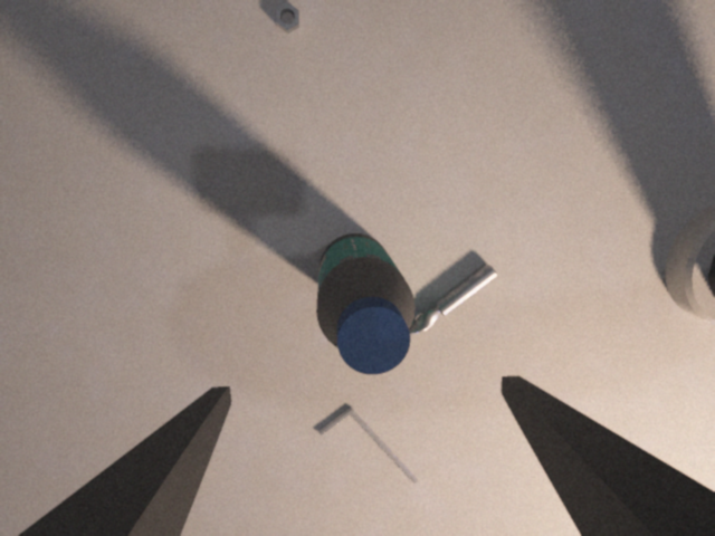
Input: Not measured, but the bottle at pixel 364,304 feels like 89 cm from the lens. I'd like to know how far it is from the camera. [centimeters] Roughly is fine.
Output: 17 cm
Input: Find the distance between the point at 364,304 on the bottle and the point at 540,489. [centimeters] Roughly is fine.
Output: 28 cm
